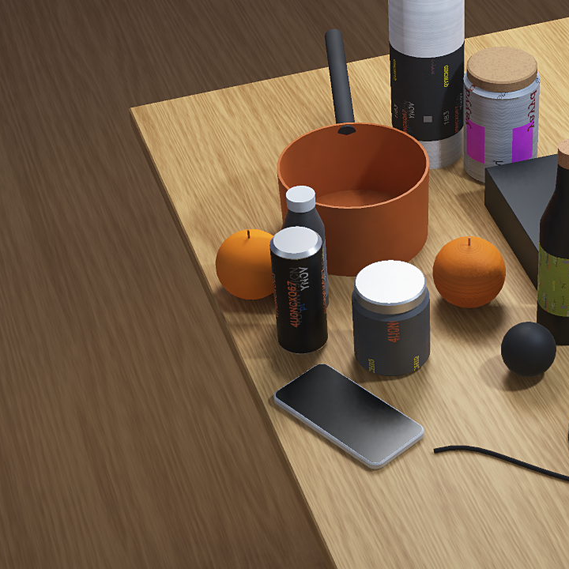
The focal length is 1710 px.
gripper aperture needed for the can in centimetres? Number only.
5
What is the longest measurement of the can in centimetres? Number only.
14
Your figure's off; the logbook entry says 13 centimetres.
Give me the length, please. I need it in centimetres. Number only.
13
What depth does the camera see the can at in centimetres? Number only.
161
